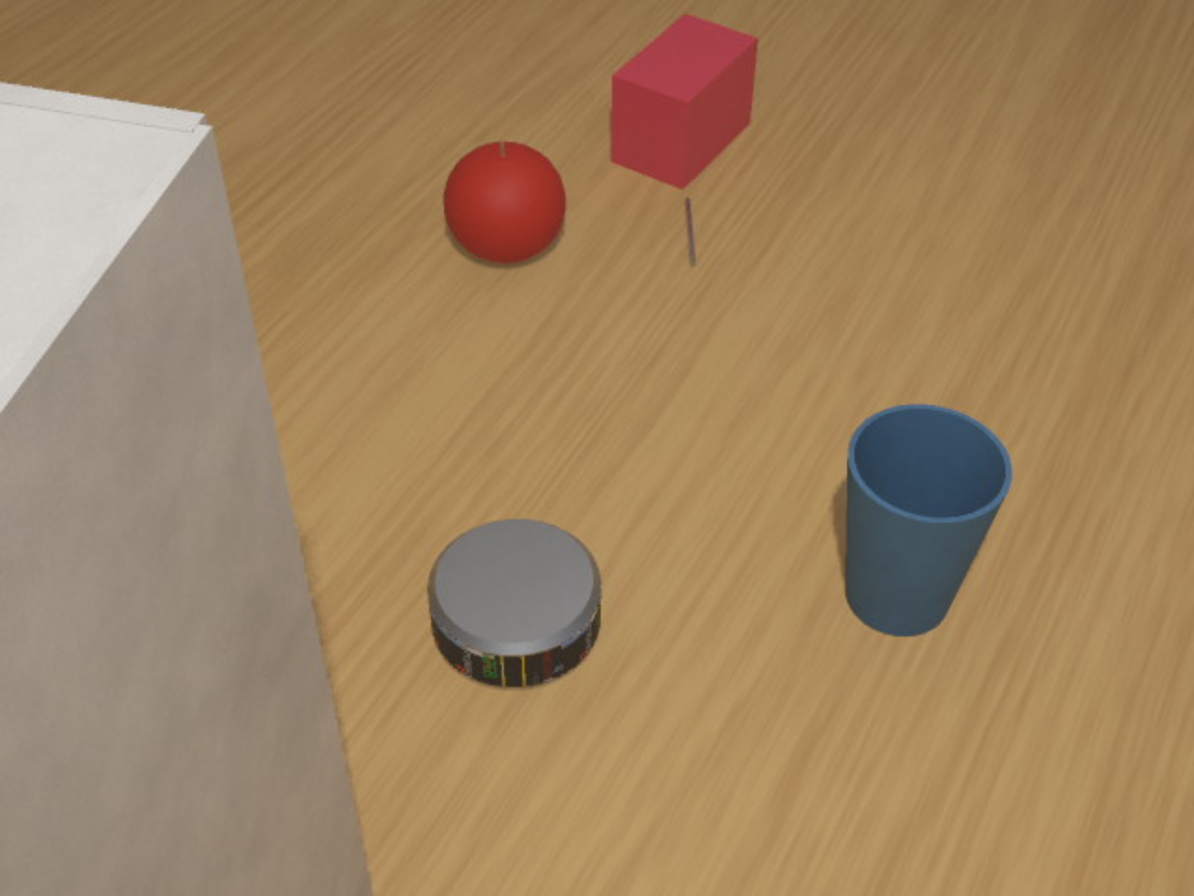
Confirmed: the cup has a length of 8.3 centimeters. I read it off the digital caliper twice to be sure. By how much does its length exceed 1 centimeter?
That comes to 7.3 centimeters.
